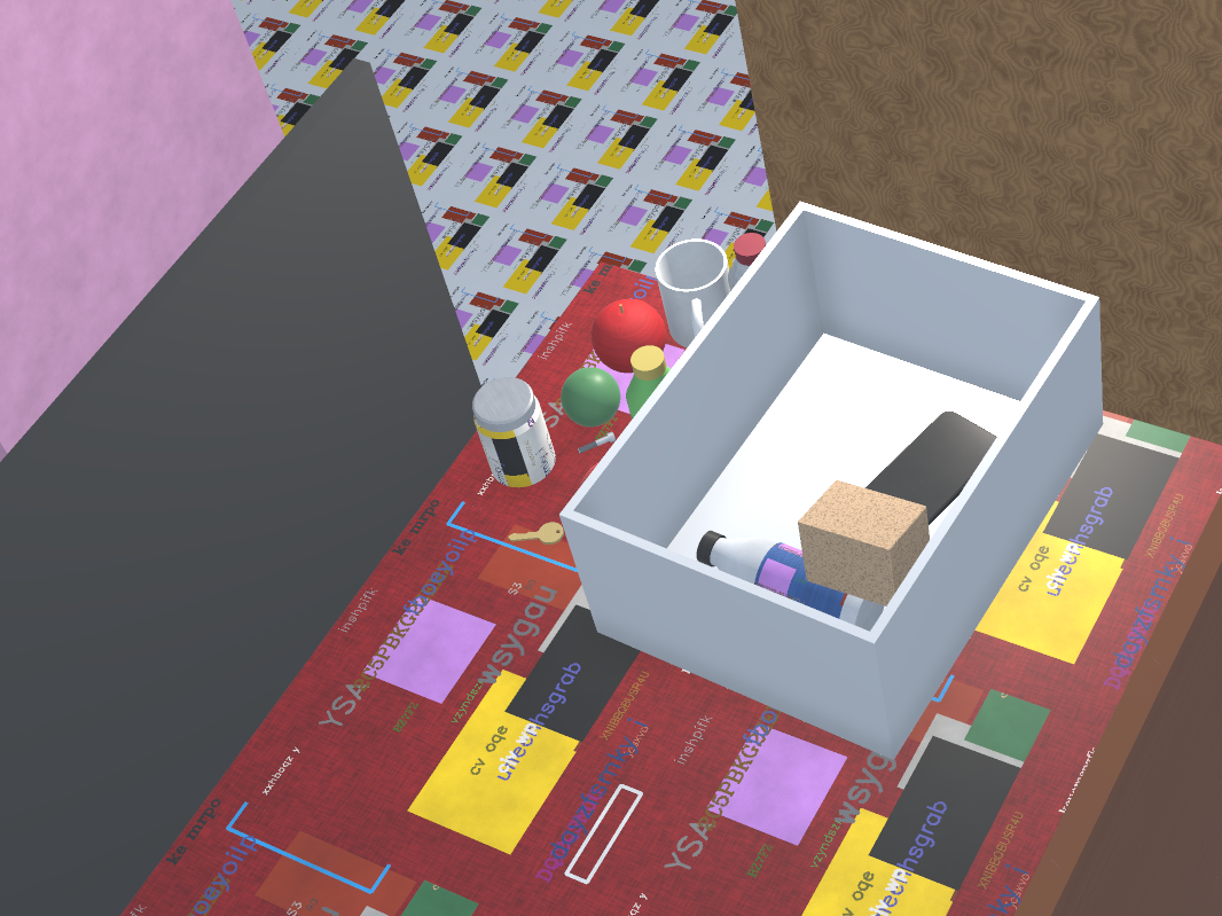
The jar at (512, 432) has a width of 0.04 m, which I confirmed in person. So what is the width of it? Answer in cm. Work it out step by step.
Actual size ~ 4.0 cm (from the question)
No estimate is needed, so the answer is 4.0 cm.
